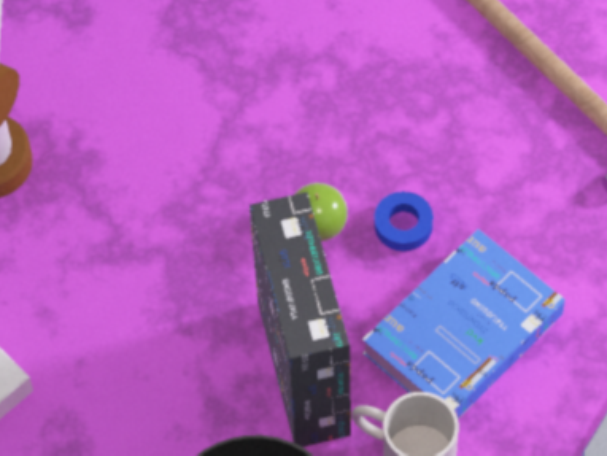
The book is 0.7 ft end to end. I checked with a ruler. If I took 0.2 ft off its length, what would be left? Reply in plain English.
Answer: It works out to 0.5 ft.
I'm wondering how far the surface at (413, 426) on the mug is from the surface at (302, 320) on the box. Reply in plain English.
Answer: Measured point to point, the surface at (302, 320) on the box and the surface at (413, 426) on the mug are 0.9 ft apart.
